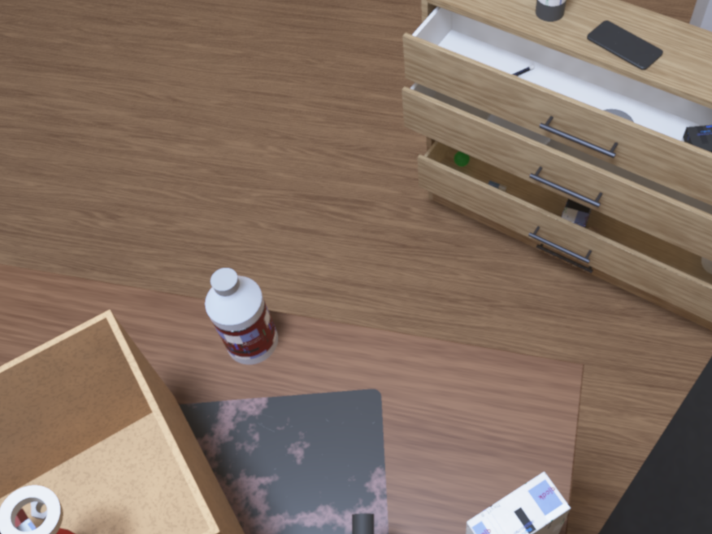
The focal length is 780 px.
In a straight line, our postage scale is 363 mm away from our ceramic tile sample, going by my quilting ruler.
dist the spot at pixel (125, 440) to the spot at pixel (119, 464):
30 mm
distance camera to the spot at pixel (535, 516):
704 mm
